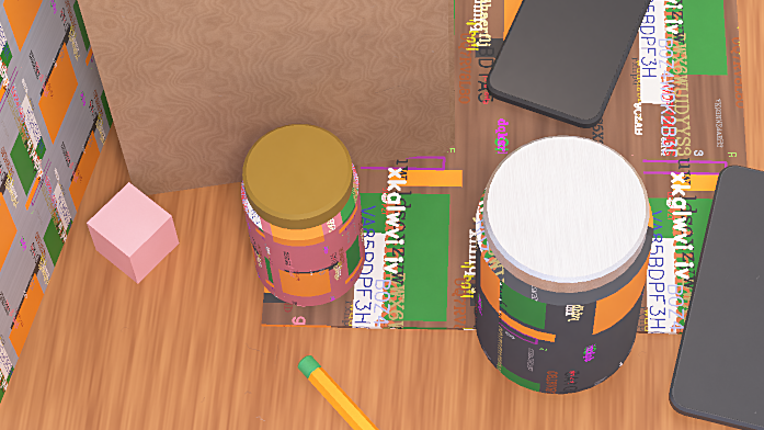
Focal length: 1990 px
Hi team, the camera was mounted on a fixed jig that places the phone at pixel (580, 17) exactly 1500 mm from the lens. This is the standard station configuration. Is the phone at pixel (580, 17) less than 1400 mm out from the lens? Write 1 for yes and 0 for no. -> 0
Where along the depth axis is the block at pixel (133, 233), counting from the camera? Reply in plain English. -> Measured from the camera, the block at pixel (133, 233) is 1374 mm away.
